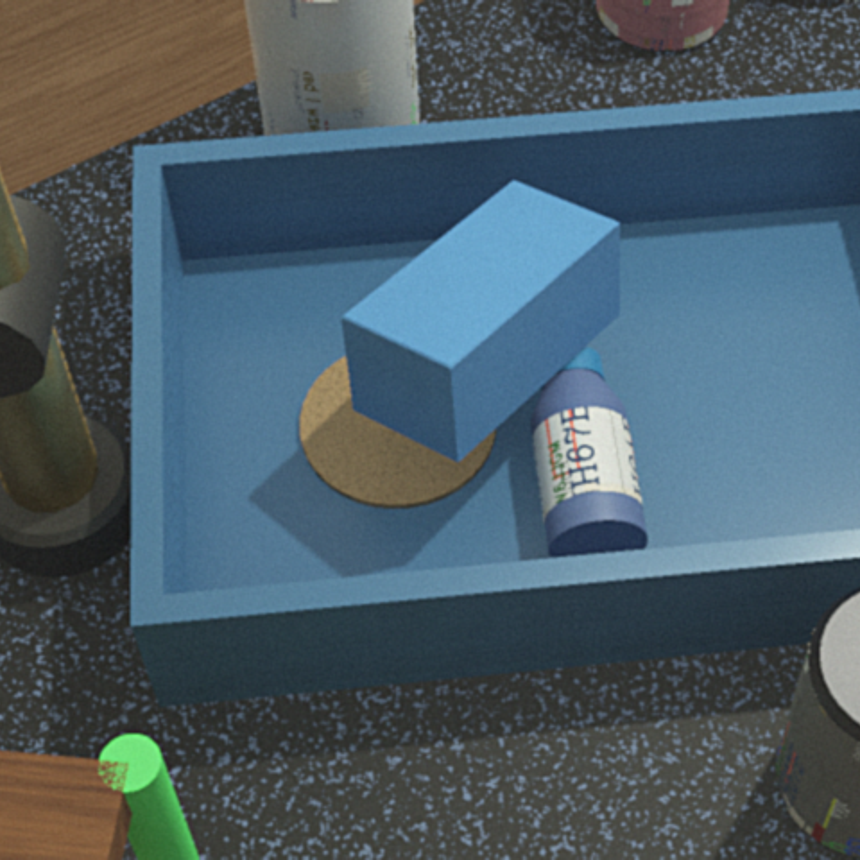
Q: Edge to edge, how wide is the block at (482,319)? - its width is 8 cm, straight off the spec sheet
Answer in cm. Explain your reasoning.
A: Real size: about 8.0 cm (your figure)
There's nothing to calculate: the width is 8.0 cm.
